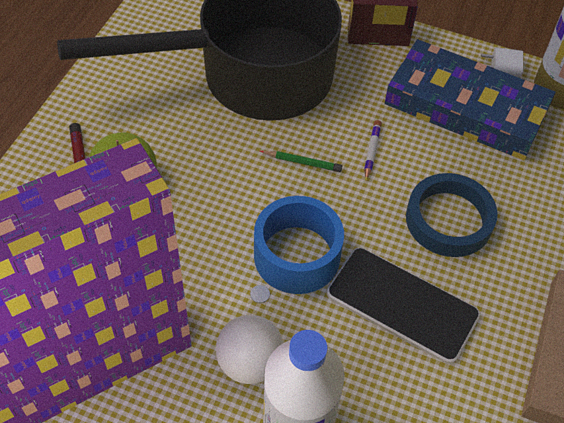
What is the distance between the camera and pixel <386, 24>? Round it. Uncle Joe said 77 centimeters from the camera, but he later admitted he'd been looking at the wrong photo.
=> 106 centimeters from the camera.
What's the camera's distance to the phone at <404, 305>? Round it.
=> Around 86 centimeters.
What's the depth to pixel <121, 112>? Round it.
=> That's 101 centimeters.
